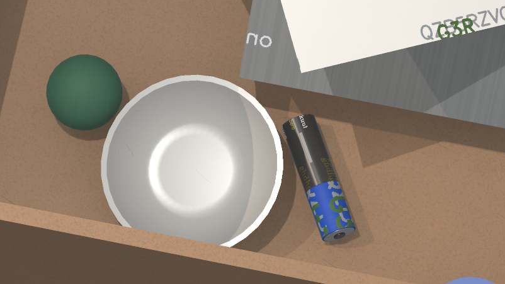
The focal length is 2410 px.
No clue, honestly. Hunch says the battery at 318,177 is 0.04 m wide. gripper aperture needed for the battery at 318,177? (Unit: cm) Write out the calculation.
Depth ≈ 124.7 cm
Edges: (301, 183), (334, 171)
Apparent span = √((334 - 301)² + (183 - 171)²) = 35 px
True span = depth × apparent span / focal length = 124.7 × 35 / 2410 = 1.8 cm
